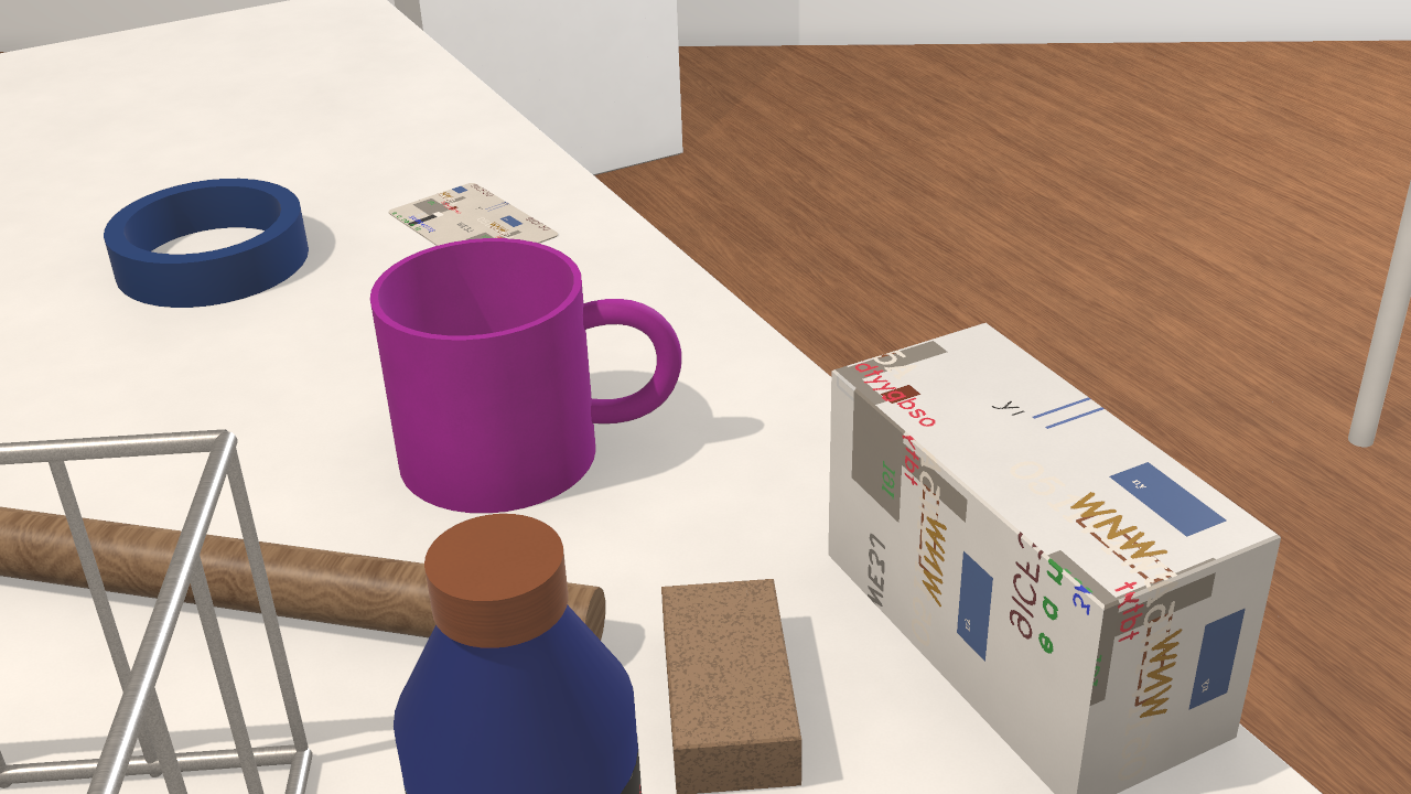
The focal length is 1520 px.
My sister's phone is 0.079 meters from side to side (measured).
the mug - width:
0.113 meters
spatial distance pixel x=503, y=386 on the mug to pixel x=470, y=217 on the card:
0.266 meters
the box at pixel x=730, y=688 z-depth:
0.471 meters
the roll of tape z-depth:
0.721 meters
